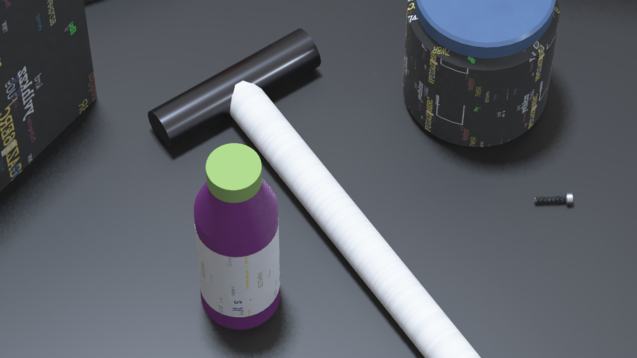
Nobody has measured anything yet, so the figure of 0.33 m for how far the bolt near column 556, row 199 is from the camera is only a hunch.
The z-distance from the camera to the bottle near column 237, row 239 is 1.26 m.
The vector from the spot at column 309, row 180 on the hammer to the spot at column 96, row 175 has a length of 0.13 m.
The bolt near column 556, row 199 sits 1.38 m from the camera.
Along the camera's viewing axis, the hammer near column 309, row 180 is 1.37 m out.
